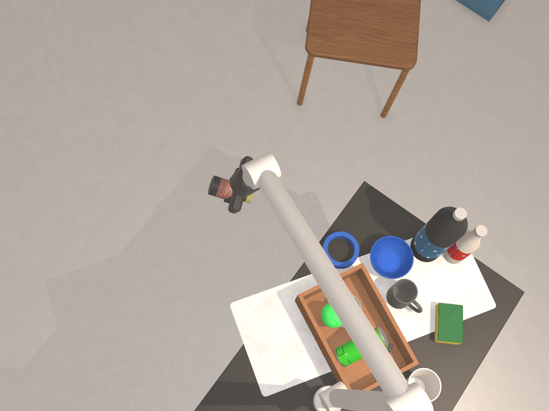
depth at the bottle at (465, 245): 1.9m.
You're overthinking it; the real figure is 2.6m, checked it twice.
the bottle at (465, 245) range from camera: 2.6m.
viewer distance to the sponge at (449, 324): 2.7m.
